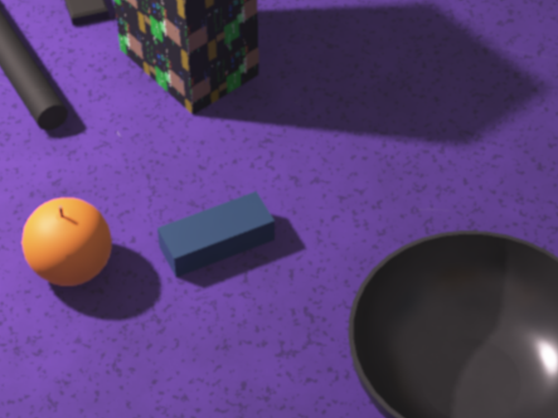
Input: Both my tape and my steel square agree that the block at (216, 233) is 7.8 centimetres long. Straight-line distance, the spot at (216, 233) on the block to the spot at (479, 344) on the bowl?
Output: 19.2 centimetres
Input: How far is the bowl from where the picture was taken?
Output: It's 91.6 centimetres away.
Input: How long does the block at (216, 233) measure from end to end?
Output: The stated value is 7.8 centimetres.
